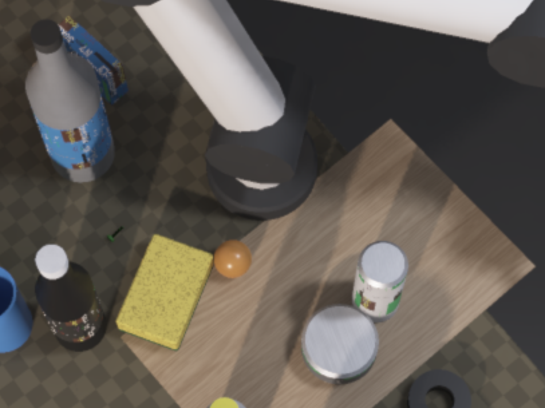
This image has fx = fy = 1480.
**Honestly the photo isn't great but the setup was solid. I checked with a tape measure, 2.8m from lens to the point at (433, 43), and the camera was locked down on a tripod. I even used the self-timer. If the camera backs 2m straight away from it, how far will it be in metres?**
4.8m

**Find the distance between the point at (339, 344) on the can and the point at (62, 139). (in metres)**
0.38m

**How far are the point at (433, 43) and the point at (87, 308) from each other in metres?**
1.42m

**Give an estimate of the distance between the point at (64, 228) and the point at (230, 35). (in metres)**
0.4m

